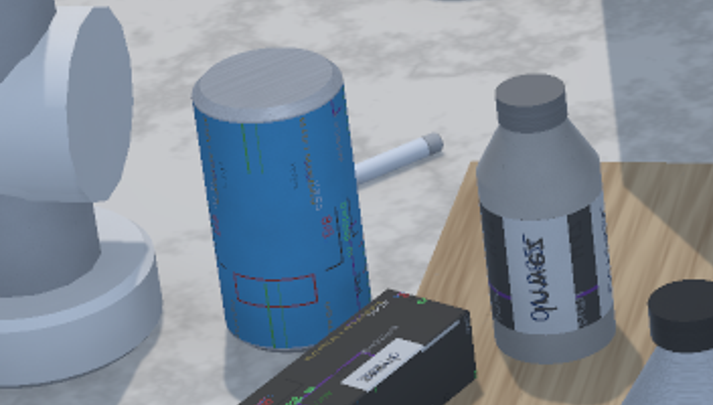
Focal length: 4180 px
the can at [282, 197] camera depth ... 5.9 feet
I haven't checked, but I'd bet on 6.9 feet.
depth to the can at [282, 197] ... 5.9 feet
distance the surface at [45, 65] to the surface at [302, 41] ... 1.1 feet
